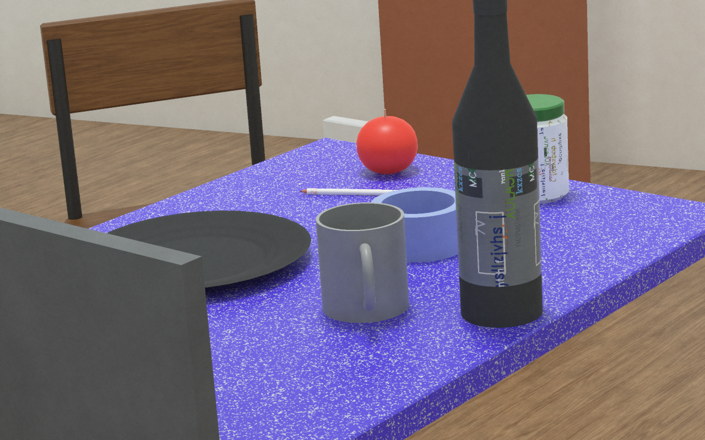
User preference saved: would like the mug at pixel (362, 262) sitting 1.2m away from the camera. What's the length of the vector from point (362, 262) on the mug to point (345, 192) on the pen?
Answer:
It's about 0.4m.
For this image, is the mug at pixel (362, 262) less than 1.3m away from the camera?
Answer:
Nope.
